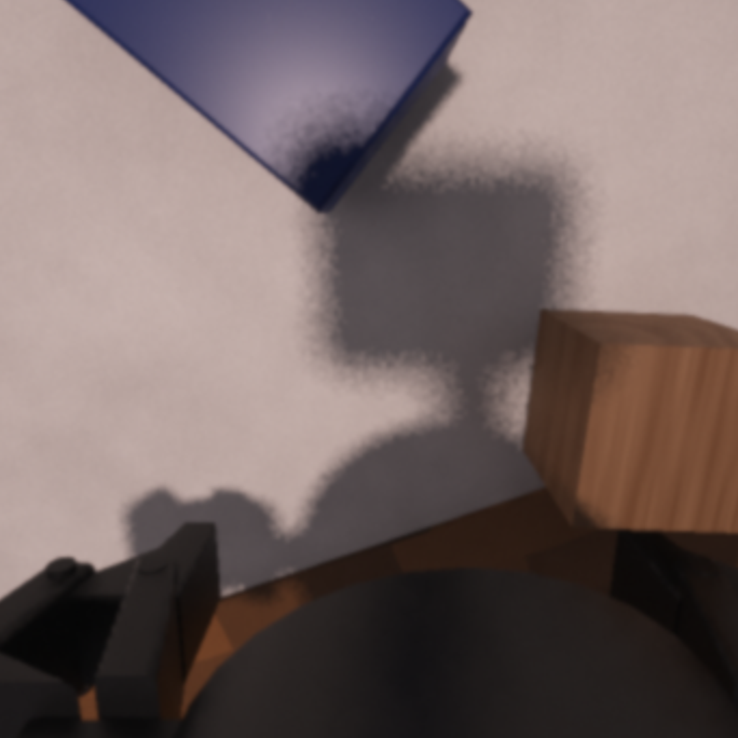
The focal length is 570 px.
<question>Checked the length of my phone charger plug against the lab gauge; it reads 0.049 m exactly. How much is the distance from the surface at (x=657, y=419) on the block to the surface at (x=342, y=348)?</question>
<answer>About 0.063 m.</answer>
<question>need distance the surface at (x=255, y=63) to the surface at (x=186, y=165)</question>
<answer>About 0.038 m.</answer>
